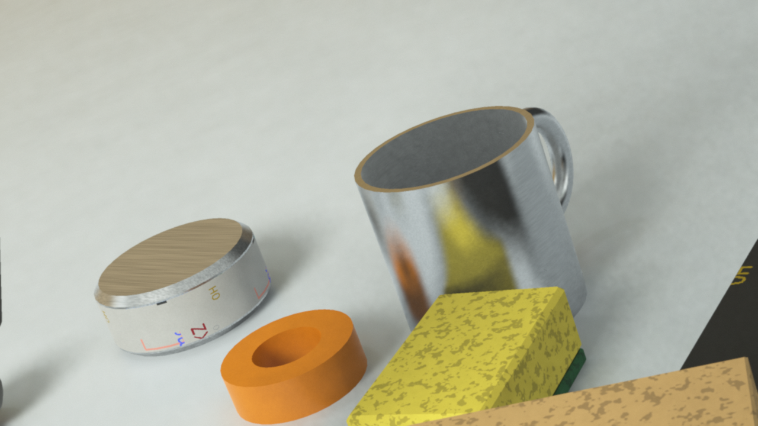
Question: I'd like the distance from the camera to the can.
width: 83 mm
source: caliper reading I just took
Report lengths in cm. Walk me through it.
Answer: Physical span = 8.3 cm (from the question)
Endpoints: (105, 321), (261, 253)
Span in the image = sqrt((261 - 105)**2 + (321 - 253)**2) = 170 px
Focal length ~ 1430 px
Distance = focal length * physical span / span in the image = 1430 * 8.3 / 170 = 69.8 cm
